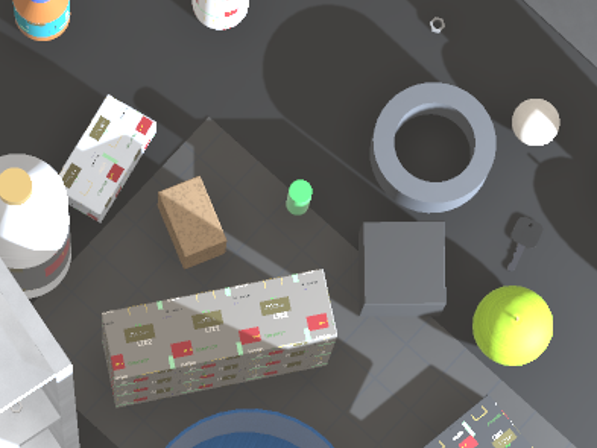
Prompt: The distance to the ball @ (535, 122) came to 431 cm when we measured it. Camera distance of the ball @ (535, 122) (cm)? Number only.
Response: 431

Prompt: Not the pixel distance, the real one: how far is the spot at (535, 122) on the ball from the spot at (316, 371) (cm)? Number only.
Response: 40

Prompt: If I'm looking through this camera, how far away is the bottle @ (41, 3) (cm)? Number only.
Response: 424

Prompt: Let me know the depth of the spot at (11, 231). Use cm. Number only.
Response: 397

